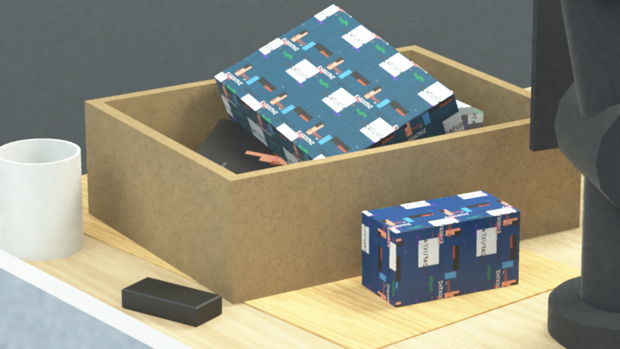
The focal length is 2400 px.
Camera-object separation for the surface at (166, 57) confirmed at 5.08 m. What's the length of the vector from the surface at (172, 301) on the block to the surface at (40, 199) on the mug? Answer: 0.17 m
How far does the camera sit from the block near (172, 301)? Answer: 1.71 m
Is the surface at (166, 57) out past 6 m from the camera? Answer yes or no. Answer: no
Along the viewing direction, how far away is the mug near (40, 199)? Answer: 1.82 m
